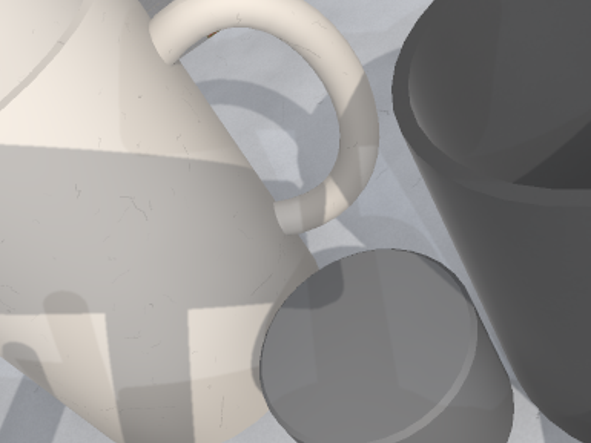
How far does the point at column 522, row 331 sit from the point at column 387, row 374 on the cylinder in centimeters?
3 centimeters
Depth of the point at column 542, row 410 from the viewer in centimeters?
17.6 centimeters
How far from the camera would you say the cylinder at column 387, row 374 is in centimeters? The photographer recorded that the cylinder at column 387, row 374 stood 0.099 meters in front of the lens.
9.9 centimeters
